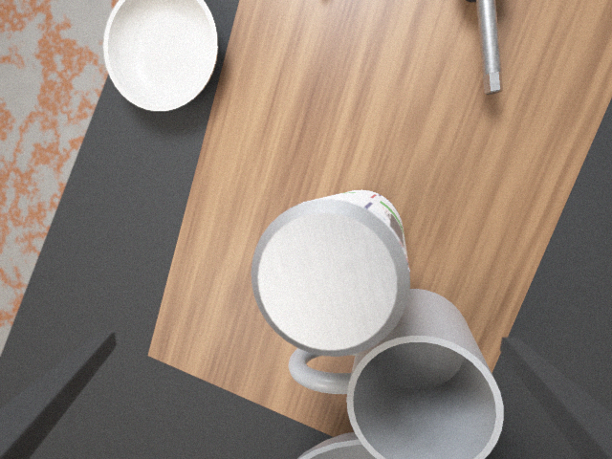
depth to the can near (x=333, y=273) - 12.9 centimetres
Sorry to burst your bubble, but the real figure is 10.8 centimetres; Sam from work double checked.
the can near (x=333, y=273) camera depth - 10.8 centimetres
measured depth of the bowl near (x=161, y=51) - 22.7 centimetres
